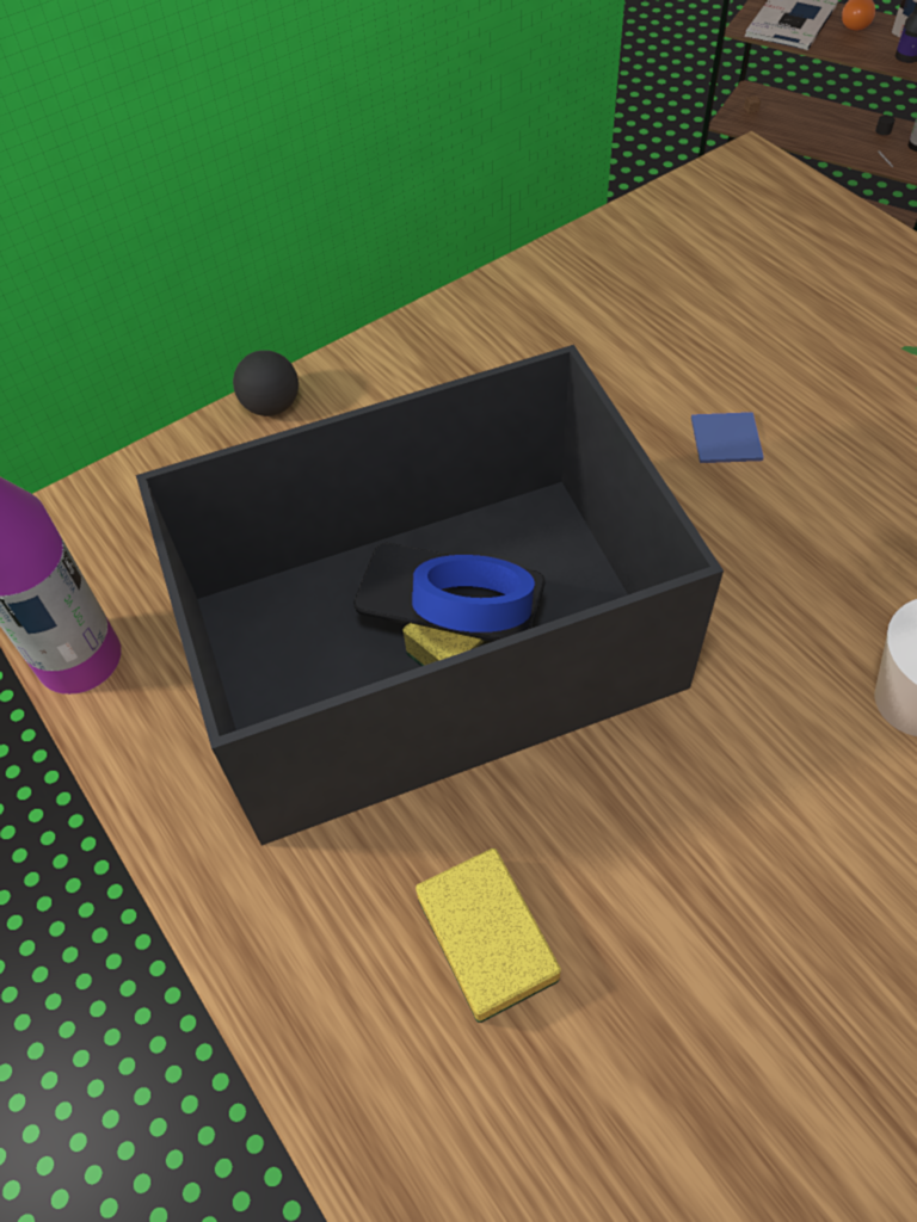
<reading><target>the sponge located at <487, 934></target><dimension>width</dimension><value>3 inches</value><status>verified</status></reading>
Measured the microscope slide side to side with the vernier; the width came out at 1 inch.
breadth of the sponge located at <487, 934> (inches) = 3
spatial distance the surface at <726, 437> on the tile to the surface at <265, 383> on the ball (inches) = 20
